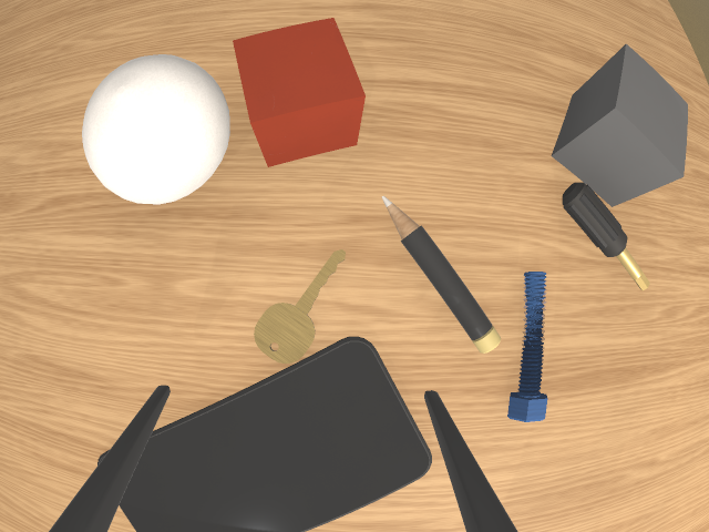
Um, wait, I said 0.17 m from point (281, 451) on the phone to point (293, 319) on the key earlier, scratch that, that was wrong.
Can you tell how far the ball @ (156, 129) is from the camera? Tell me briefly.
Roughly 0.11 m.
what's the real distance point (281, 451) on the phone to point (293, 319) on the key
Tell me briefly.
approx 0.061 m
